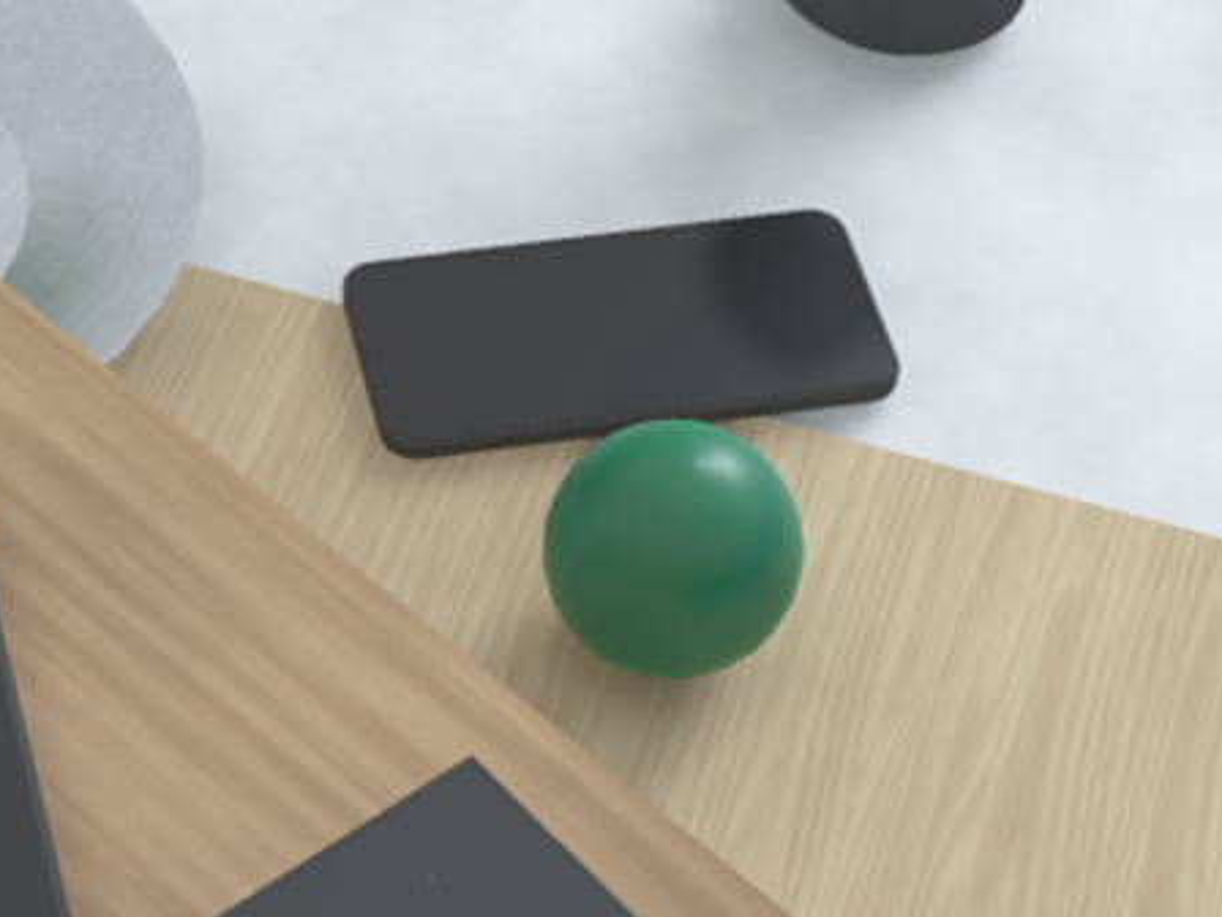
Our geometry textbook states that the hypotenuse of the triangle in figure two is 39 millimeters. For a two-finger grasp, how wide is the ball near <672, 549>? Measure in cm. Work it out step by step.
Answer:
Distance ≈ 91.4 cm
Edges: (544, 549), (803, 549)
Apparent size = 803 − 544 = 259 px
Focal length ≈ 3640 px
Real size = distance × apparent size / focal length = 91.4 × 259 / 3640 = 6.5 cm
